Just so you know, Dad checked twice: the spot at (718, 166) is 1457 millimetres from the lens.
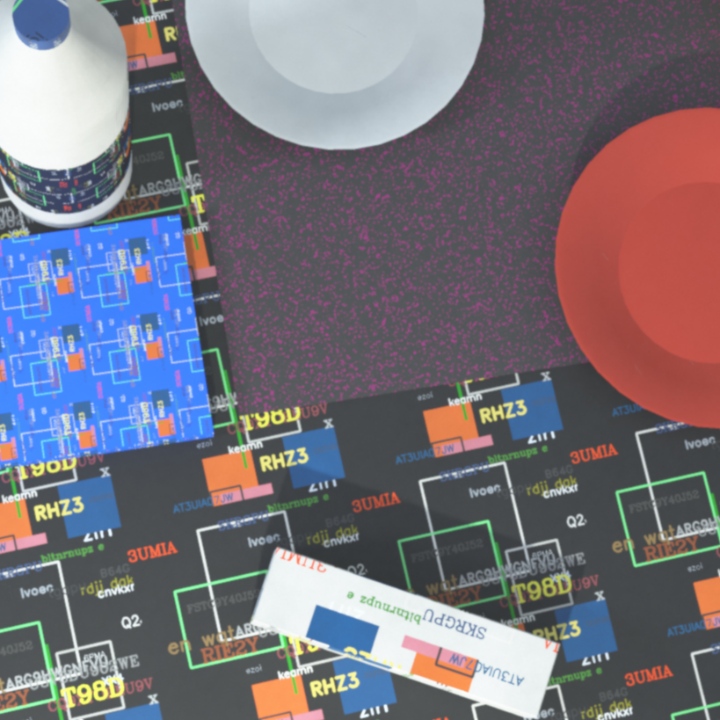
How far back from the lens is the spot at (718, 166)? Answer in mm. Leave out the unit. 1457
